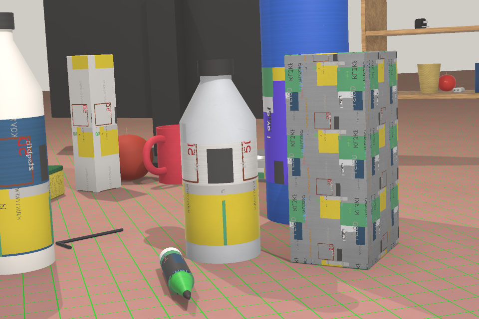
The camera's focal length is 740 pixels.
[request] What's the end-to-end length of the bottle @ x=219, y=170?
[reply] Approx. 16.5 cm.
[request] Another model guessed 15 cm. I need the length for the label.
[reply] Approx. 16.5 cm.
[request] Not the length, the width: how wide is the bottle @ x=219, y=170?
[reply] Approx. 6.2 cm.
